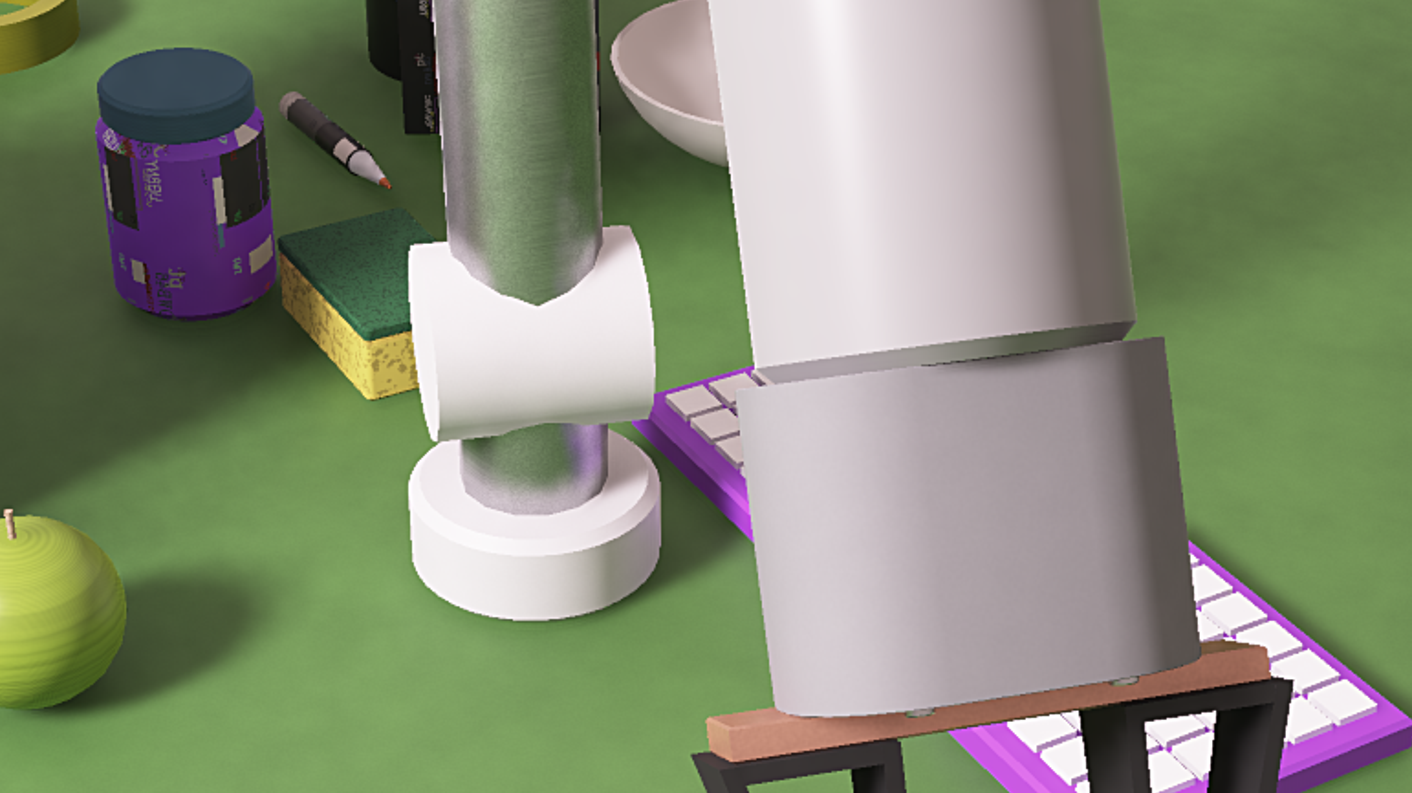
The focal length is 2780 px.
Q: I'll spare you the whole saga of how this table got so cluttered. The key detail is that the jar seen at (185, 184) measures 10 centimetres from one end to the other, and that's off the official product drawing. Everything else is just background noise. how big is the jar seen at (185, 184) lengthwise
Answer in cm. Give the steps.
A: True size = 10.0 cm (your figure)
So the length is 10.0 cm.
